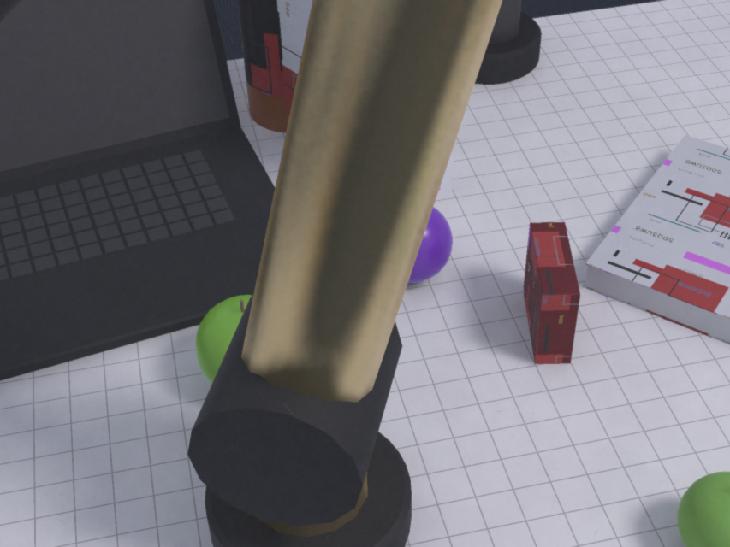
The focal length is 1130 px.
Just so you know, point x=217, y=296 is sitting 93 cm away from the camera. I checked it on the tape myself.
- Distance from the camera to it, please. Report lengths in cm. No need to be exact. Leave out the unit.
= 93
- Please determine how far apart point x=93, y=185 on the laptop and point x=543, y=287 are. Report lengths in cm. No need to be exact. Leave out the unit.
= 45
